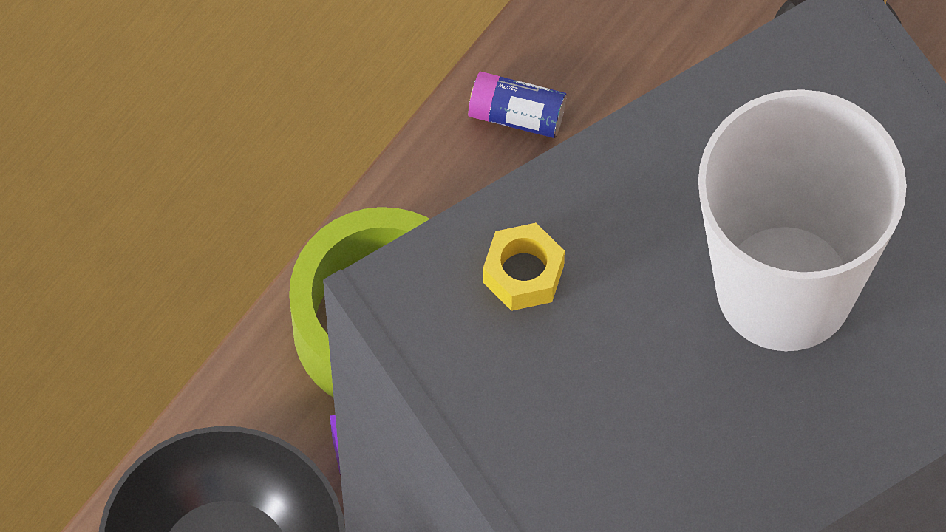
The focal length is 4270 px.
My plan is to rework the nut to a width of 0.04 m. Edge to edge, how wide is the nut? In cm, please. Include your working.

Distance ≈ 188.6 cm
Opposite edges: (487, 255), (559, 278)
Size in the image = √((559 - 487)² + (278 - 255)²) = 76 px
Real size = distance × size in the image / focal length = 188.6 × 76 / 4270 = 3.4 cm
